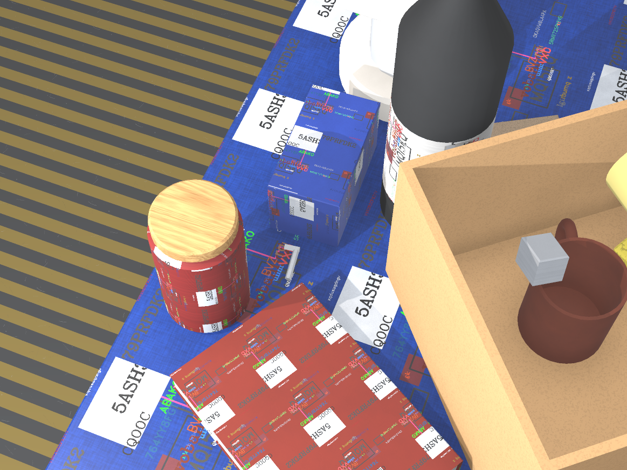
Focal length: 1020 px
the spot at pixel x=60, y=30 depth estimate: 76.5 inches
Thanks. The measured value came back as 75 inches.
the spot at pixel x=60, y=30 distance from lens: 75 inches
